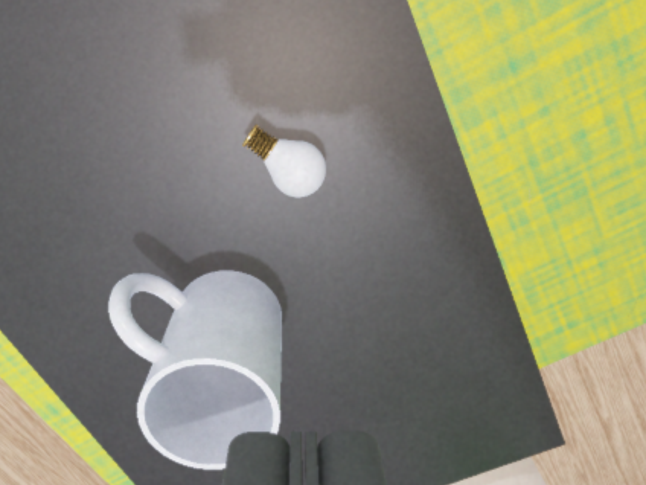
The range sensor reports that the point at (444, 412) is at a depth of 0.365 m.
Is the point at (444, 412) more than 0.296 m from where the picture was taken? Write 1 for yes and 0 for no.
1
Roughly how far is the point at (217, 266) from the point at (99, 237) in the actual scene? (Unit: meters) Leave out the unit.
0.071
